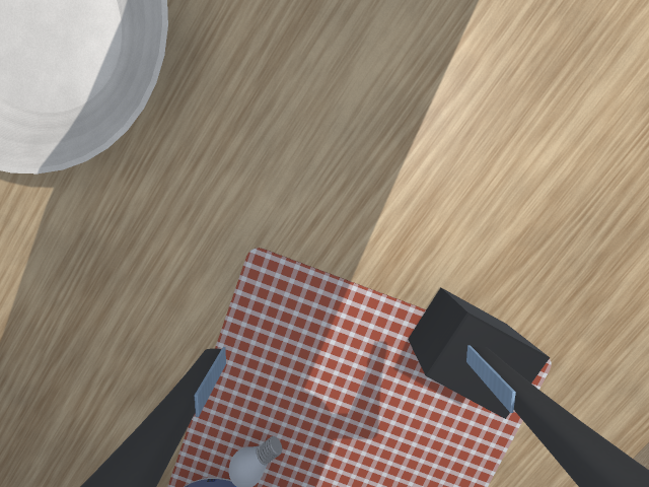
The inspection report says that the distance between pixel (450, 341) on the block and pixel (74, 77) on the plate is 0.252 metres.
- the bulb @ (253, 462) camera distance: 0.208 metres.
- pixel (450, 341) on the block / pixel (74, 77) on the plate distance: 0.252 metres.
